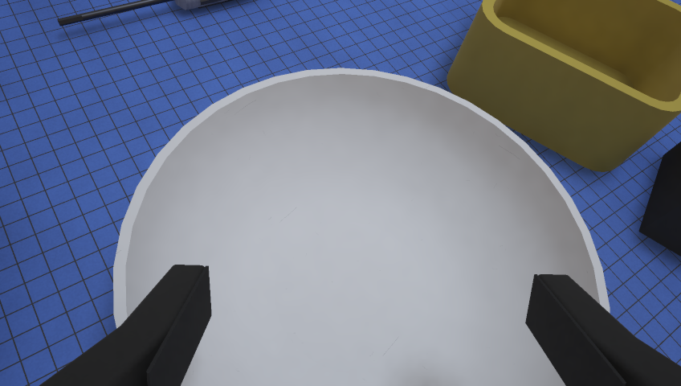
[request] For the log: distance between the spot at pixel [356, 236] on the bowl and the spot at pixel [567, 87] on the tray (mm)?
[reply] roughly 110 mm
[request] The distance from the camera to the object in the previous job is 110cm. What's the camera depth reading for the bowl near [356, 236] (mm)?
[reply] 184 mm or so.
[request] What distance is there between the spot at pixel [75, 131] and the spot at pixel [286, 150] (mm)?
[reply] Roughly 88 mm in a straight line.
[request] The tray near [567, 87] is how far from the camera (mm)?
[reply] The depth is 201 mm.
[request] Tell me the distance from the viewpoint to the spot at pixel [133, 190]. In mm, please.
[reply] Maybe 184 mm.
